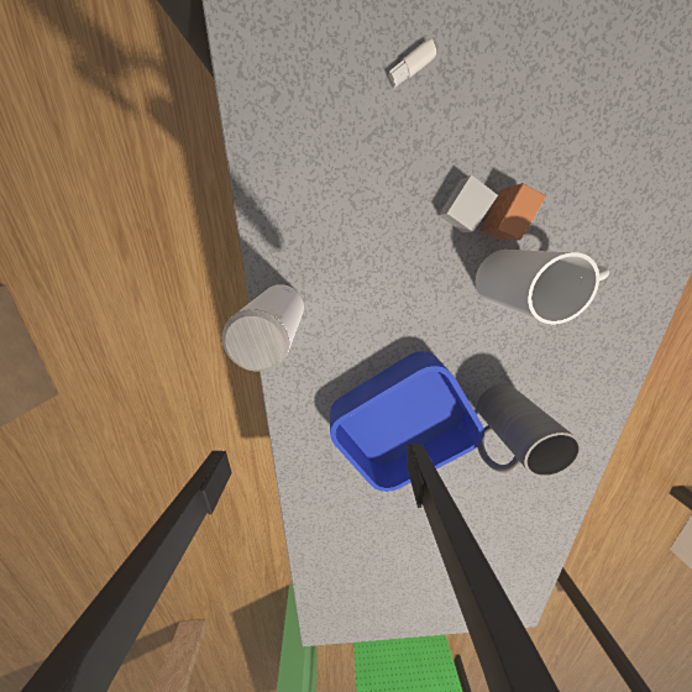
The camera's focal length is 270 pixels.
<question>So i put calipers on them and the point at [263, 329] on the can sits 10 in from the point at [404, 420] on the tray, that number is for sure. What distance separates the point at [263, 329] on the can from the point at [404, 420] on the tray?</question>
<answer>10 in</answer>
